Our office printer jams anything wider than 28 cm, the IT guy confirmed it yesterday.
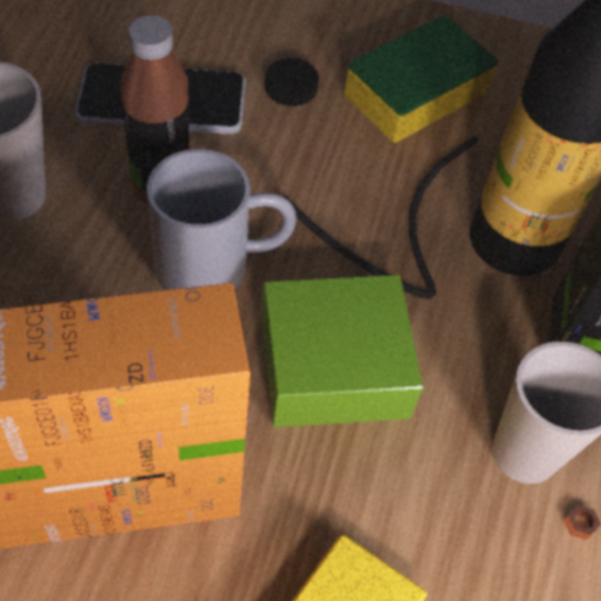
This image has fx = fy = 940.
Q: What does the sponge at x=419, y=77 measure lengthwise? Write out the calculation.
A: Depth ≈ 83.2 cm
Edge pixels: (360, 109), (478, 44)
Size in pixels = √((478 - 360)² + (109 - 44)²) = 135 px
True size = depth × size in pixels / focal length = 83.2 × 135 / 940 = 11.9 cm
